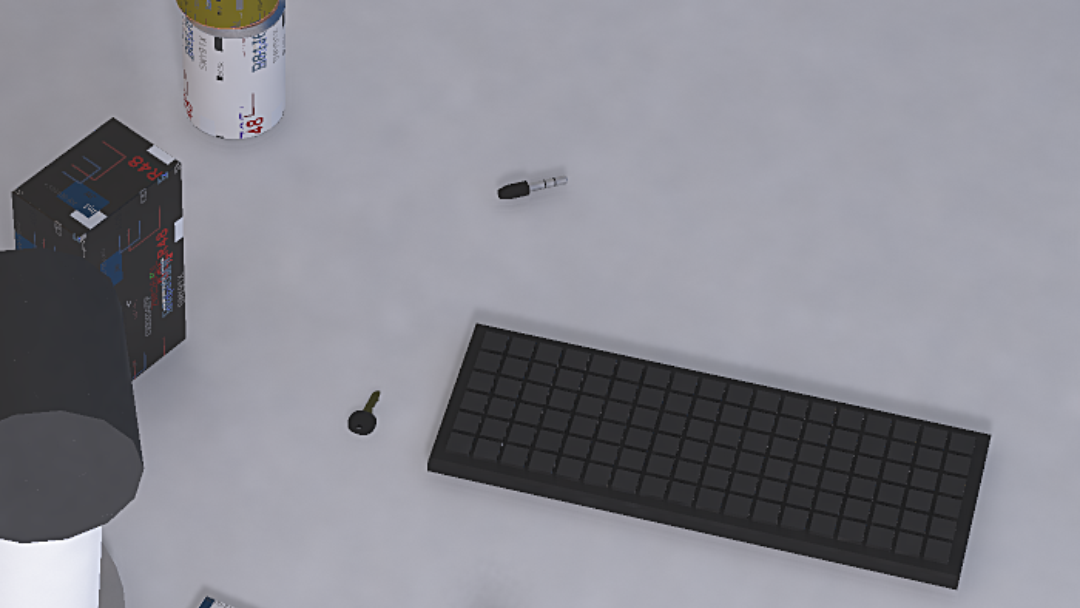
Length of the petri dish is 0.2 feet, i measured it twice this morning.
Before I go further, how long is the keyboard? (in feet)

Maybe 1.2 feet.

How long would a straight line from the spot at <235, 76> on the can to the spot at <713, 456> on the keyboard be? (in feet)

That's roughly 1.5 feet.

